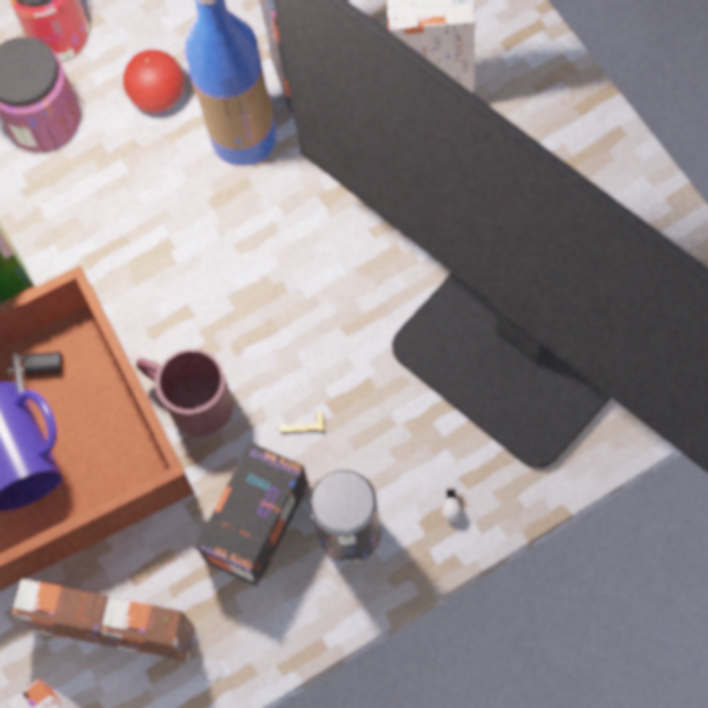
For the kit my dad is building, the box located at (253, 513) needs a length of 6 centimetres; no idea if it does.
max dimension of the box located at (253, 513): 13 centimetres
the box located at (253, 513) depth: 158 centimetres
